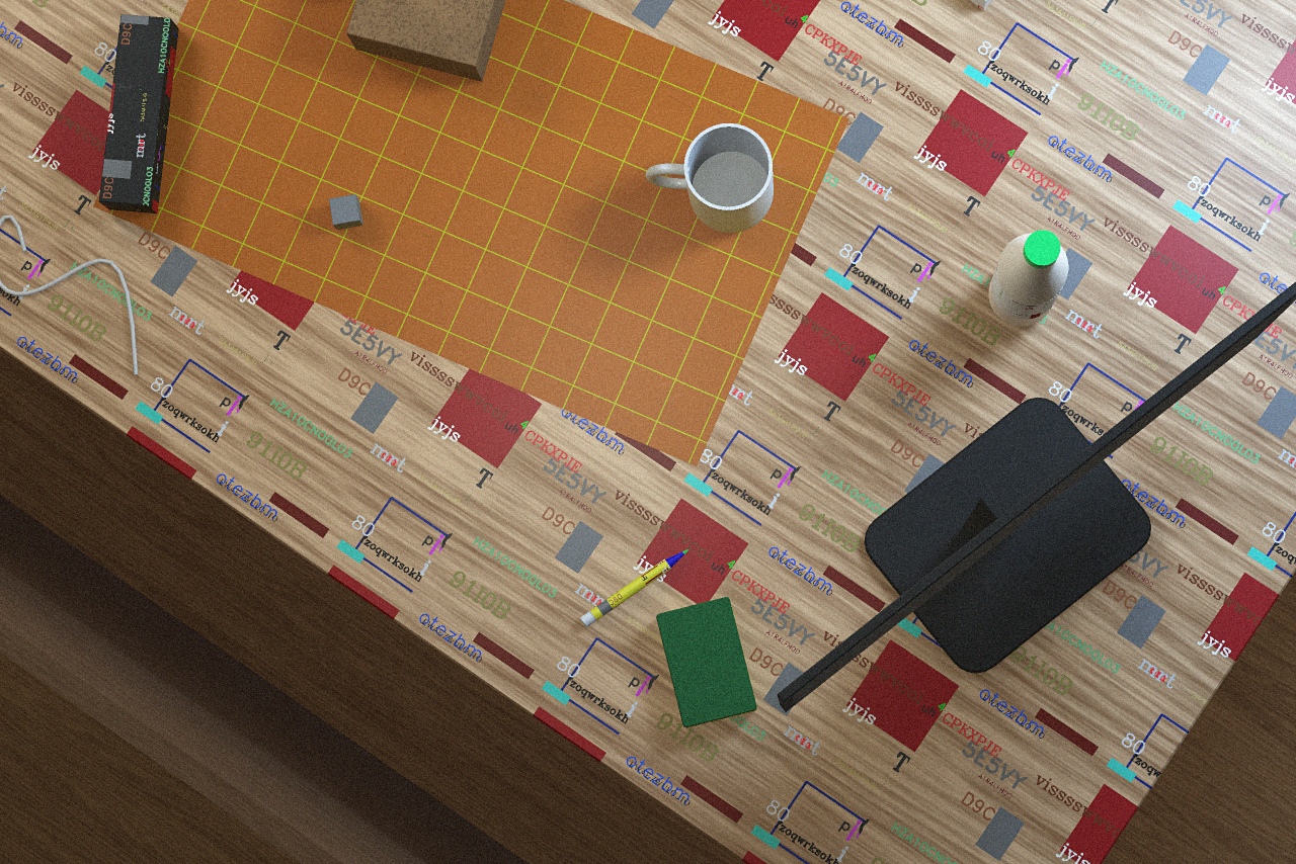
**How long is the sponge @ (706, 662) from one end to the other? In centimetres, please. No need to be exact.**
10 centimetres

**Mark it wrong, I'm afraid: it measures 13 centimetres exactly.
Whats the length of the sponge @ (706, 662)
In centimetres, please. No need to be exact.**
13 centimetres

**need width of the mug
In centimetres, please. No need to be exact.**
11 centimetres

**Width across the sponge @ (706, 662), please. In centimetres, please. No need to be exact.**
8 centimetres

